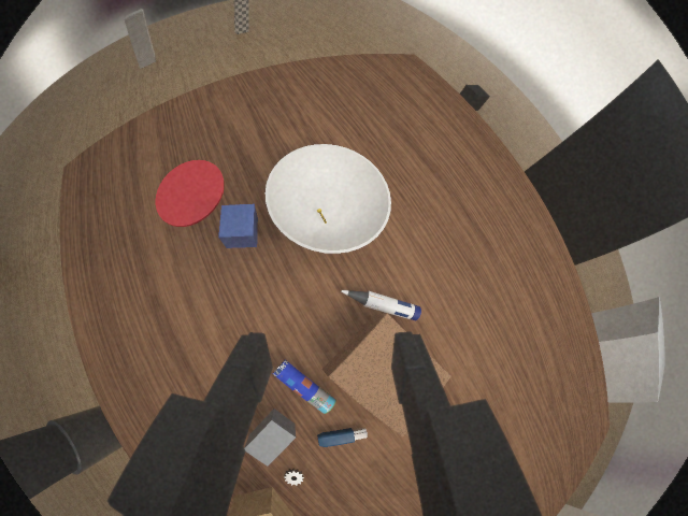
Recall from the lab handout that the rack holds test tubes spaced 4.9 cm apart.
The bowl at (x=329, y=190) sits 31 cm from the camera.
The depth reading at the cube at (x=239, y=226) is 23.8 cm.
